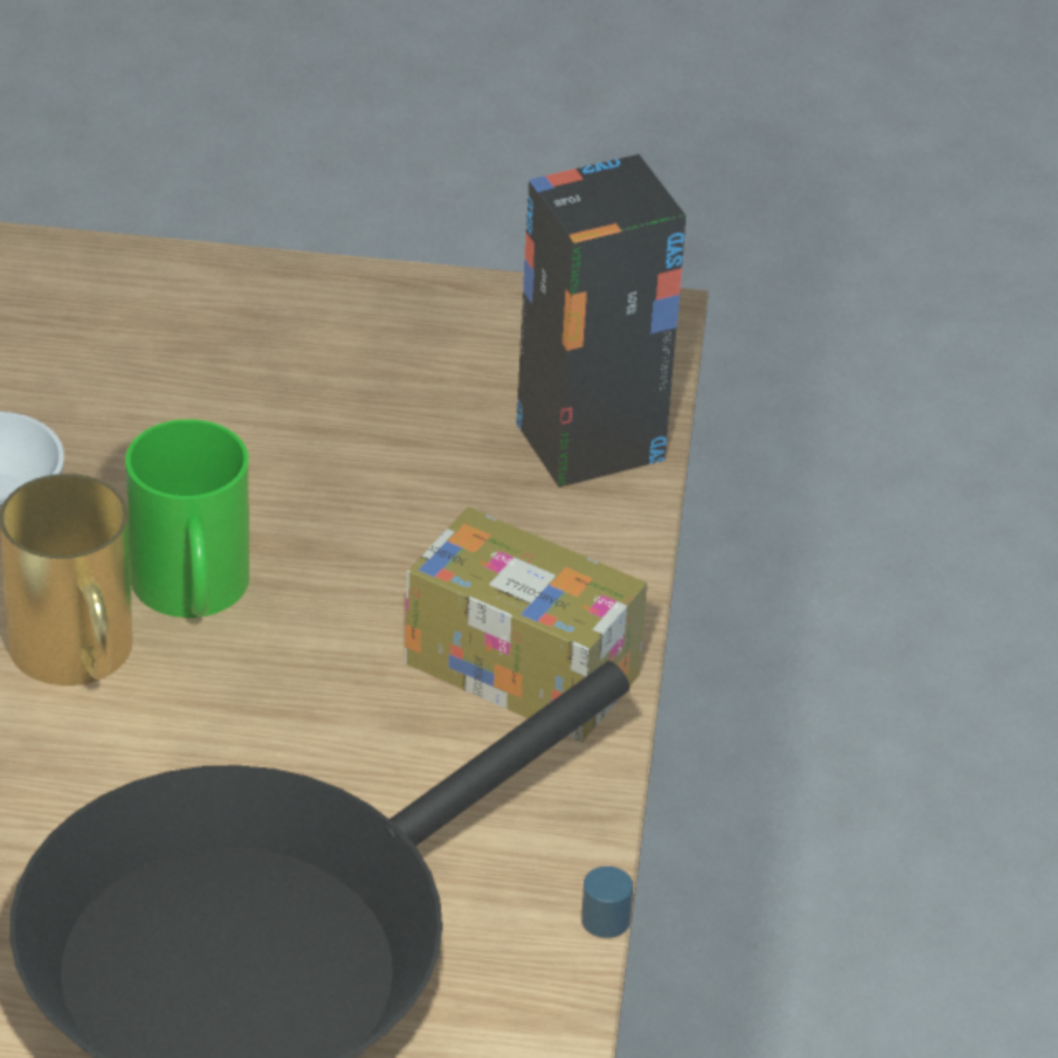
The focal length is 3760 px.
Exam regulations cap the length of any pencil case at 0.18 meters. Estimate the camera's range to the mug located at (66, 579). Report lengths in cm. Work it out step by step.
Real span ≈ 7.6 cm
Endpoints: (3, 583), (130, 575)
Span in the image = √((130 − 3)² + (583 − 575)²) = 127 px
Distance from the camera = focal length × real span / span in the image = 3760 × 7.6 / 127 = 225.0 cm
